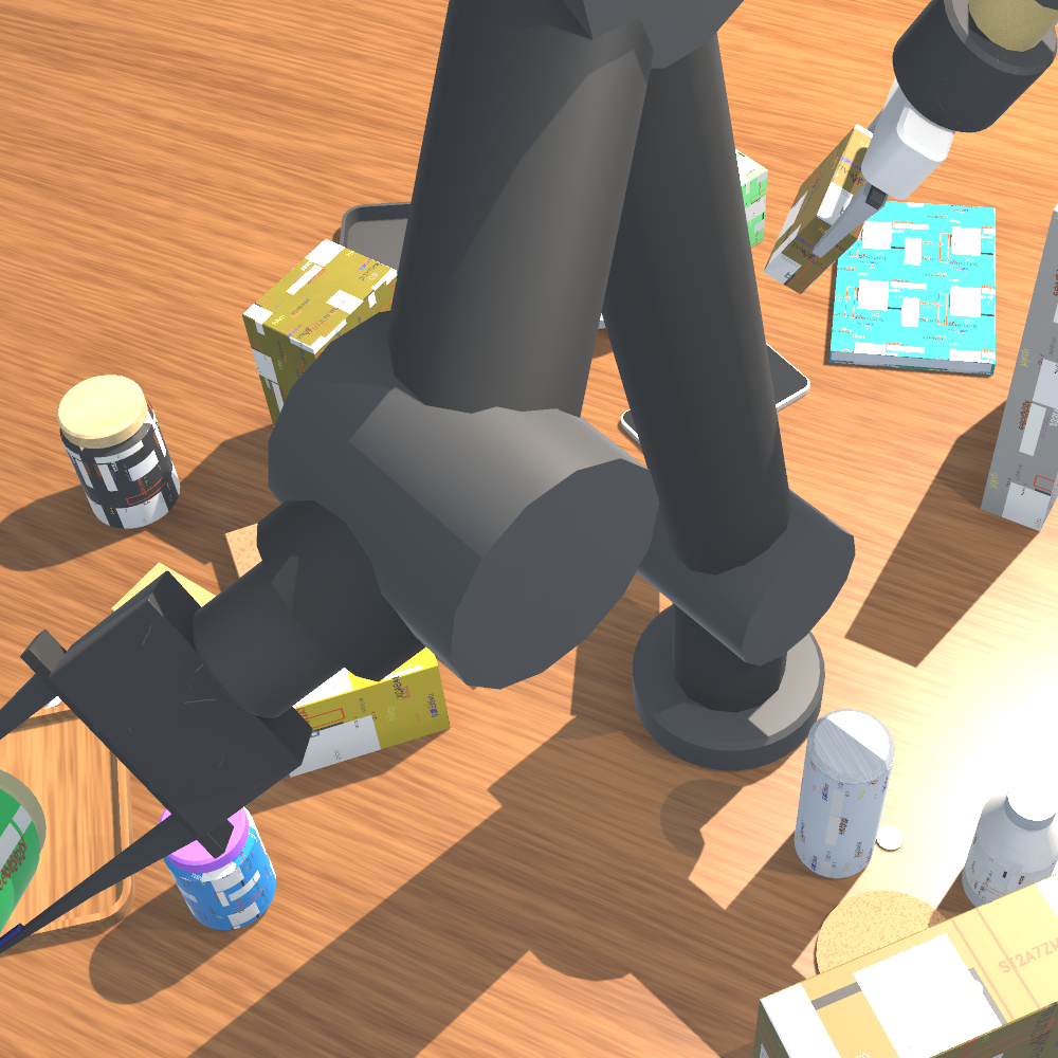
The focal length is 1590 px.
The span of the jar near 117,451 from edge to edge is 7 cm.
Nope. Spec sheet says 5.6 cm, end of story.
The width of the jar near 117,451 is 5.6 cm.
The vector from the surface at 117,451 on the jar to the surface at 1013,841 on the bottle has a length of 56.3 cm.
